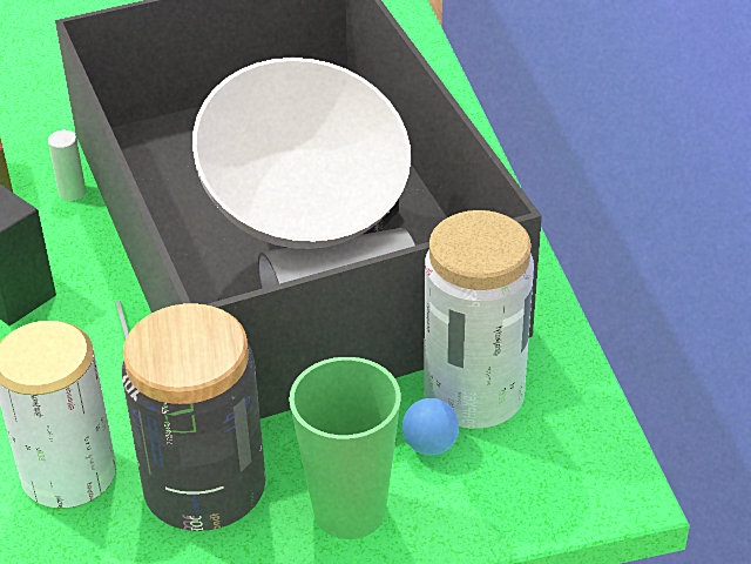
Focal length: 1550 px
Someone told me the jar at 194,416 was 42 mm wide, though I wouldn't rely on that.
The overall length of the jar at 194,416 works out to 154 mm.
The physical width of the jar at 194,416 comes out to 81 mm.
